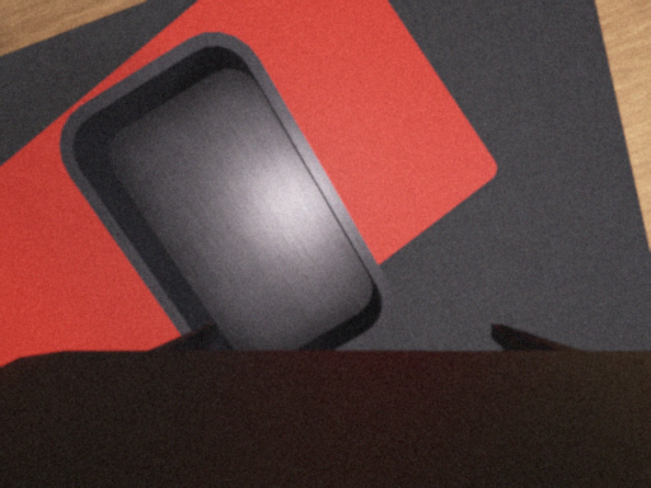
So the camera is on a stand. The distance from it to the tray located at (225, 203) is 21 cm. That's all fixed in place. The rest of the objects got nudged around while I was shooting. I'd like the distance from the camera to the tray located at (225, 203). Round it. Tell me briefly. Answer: 21 cm.
